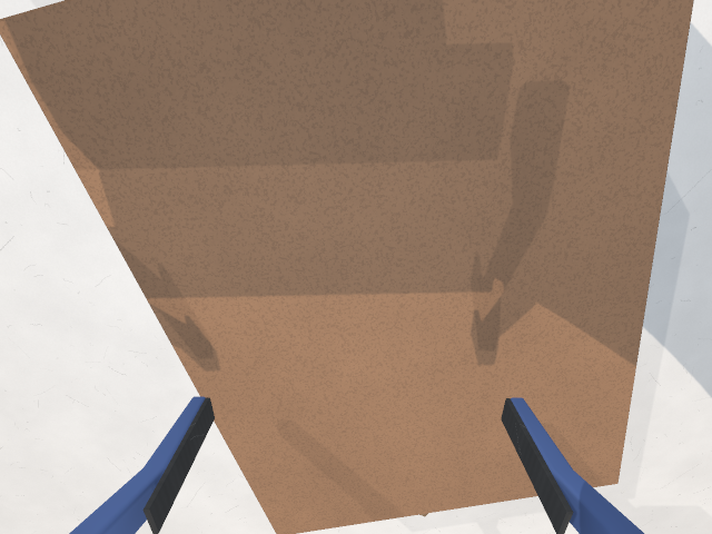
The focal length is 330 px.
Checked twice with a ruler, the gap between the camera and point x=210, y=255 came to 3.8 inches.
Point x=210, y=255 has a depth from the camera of 3.8 inches.
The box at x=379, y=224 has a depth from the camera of 3.7 inches.
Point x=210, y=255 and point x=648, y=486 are 13 inches apart.
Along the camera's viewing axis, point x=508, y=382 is 4.7 inches out.
